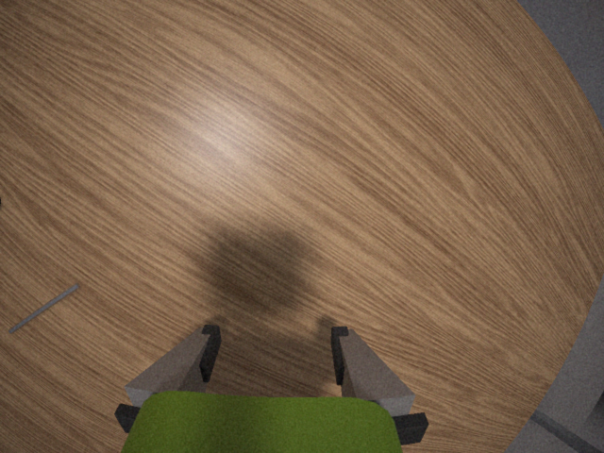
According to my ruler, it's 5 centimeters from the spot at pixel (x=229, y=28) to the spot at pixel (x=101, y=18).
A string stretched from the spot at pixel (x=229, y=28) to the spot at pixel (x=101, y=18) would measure 5 centimeters.
